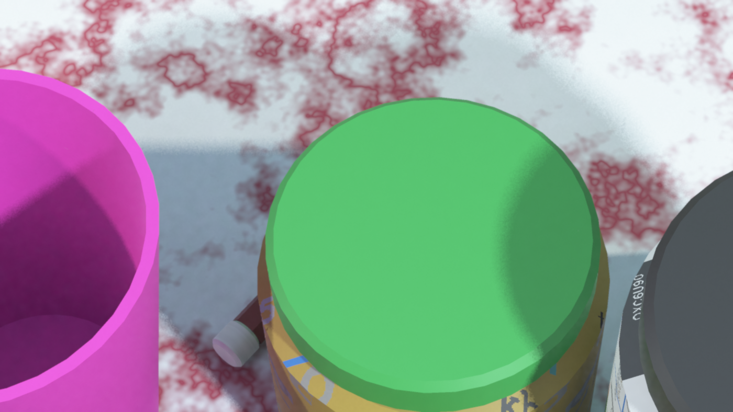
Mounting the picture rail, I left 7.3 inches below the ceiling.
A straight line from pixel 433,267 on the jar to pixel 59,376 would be 3 inches long.
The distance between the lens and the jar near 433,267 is 18 inches.
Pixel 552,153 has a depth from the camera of 19 inches.
